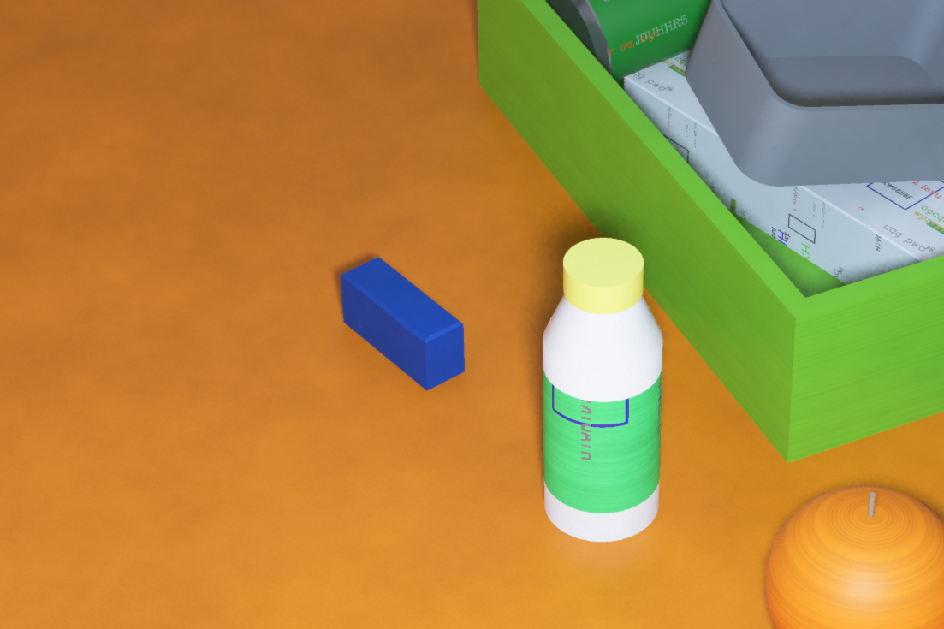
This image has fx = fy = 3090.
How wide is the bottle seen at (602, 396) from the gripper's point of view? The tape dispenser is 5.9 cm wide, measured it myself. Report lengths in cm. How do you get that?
Distance from the camera ≈ 117.8 cm
Edge pixels: (543, 389), (661, 389)
Size in pixels = 661 - 543 = 118 px
True size = distance from the camera × size in pixels / focal length = 117.8 × 118 / 3090 = 4.5 cm
